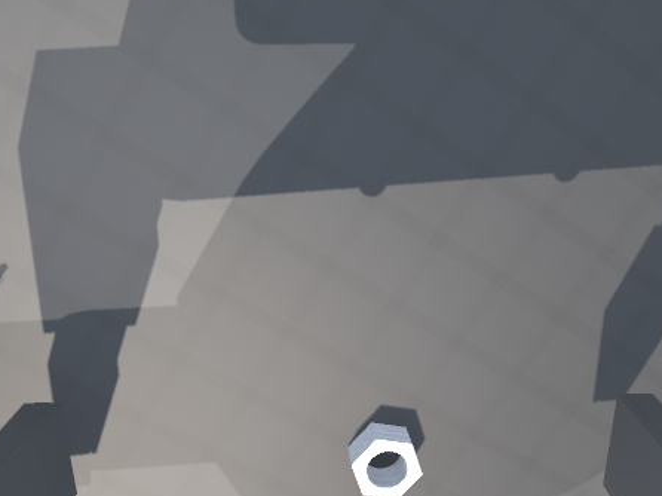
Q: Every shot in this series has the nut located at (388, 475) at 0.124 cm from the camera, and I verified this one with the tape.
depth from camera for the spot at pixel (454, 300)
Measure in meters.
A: 0.119m.
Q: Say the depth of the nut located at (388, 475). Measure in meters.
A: I think there's been a mix-up: it looks like 0.124m, not 0.124 cm.
